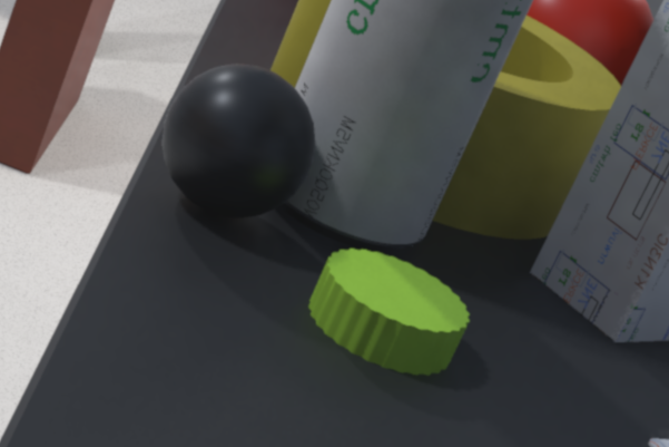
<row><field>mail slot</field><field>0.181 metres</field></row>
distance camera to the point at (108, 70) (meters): 2.634
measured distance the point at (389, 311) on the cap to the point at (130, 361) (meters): 0.078
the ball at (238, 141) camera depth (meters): 0.477
